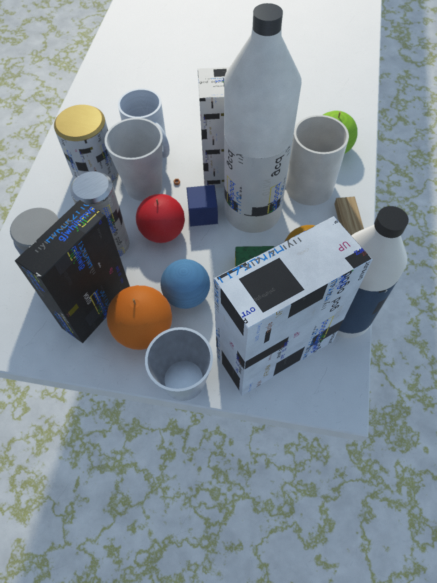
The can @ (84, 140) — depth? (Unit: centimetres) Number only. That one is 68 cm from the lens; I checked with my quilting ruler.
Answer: 68
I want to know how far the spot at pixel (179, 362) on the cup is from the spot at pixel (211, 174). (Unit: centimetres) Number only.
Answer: 29.6
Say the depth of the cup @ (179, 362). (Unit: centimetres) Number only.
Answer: 62.3
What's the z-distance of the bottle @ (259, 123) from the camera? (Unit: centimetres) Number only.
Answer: 54.5
